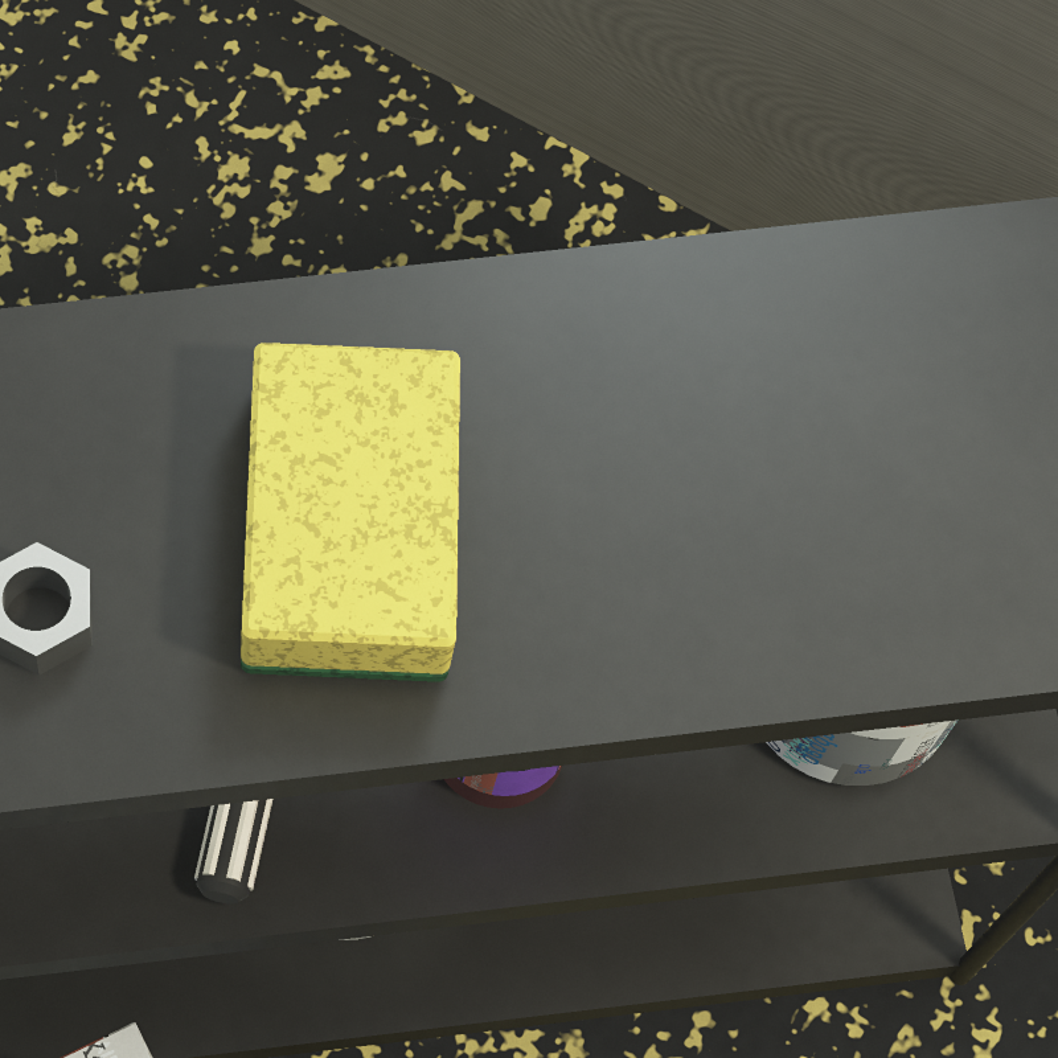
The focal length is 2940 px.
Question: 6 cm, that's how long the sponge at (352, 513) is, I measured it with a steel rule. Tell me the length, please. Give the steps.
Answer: Physical size ≈ 6.0 cm (as stated)
There's nothing to calculate: the length is 6.0 cm.
